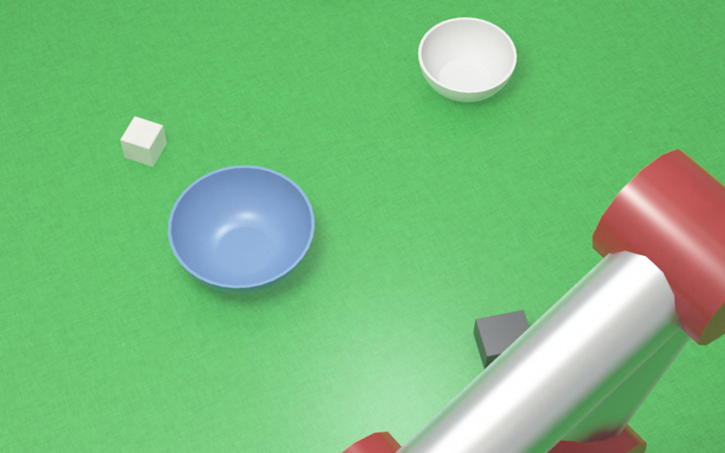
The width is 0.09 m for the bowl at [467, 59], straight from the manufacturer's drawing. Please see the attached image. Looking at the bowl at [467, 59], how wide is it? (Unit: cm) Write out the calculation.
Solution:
Physical span ≈ 9.0 cm (as stated)
There's nothing to calculate: the width is 9.0 cm.
